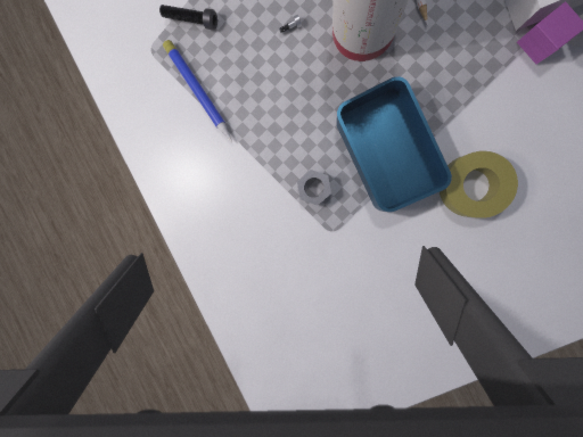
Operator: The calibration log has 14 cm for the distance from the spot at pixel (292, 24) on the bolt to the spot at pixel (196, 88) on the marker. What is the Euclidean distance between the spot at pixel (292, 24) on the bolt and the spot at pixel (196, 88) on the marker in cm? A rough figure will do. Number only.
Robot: 14
